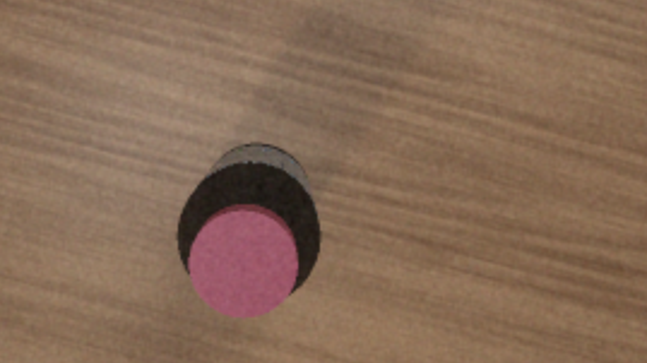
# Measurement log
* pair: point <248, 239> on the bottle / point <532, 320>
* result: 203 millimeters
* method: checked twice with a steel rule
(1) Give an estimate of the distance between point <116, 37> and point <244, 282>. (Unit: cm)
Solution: 17.7 centimetres
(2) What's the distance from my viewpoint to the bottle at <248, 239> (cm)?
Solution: 26.1 centimetres
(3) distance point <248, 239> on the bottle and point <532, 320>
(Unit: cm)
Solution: 20.3 centimetres
